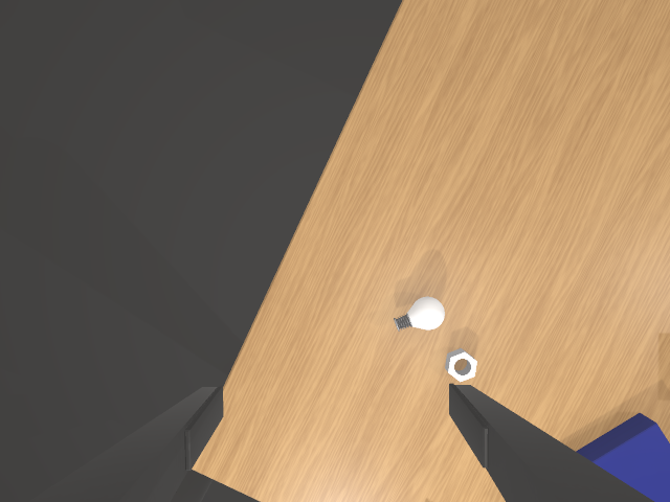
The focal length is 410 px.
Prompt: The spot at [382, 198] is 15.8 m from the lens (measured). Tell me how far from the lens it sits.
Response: About 15.8 in, going by the photo. Is 15.8 m a typo?

